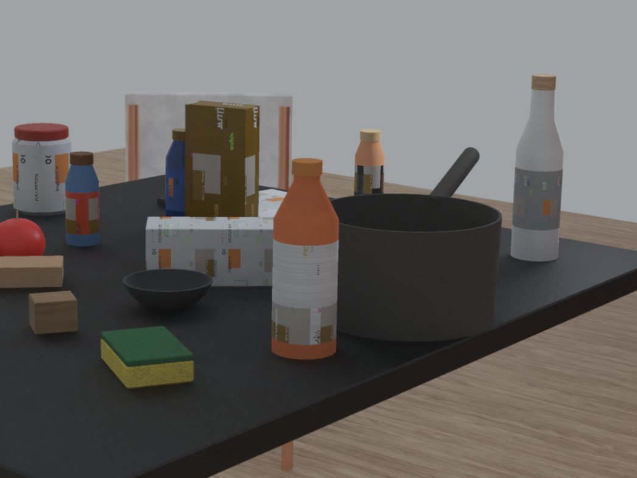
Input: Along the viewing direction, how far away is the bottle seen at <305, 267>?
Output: ~4.6 feet
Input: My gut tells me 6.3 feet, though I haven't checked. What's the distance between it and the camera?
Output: ~4.6 feet
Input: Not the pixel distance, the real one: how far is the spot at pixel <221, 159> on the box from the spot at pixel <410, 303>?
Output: ~1.6 feet
